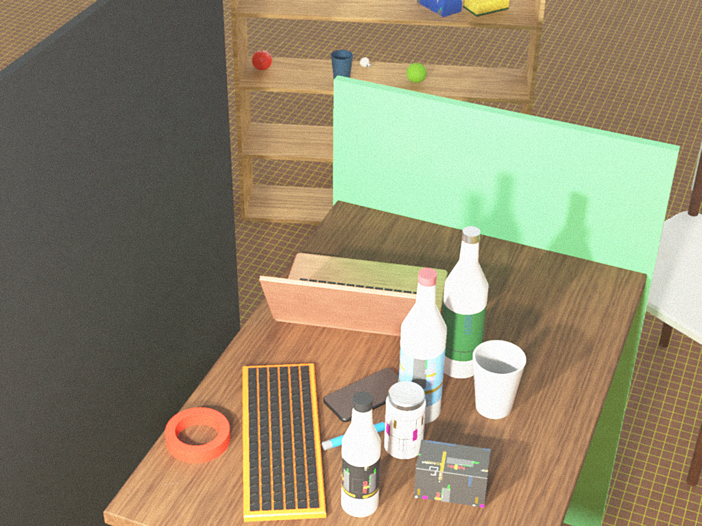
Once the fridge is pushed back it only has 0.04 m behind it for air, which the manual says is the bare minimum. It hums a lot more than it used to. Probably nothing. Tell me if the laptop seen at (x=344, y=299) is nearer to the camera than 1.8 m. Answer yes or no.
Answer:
No.
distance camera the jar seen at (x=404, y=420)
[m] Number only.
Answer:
1.97
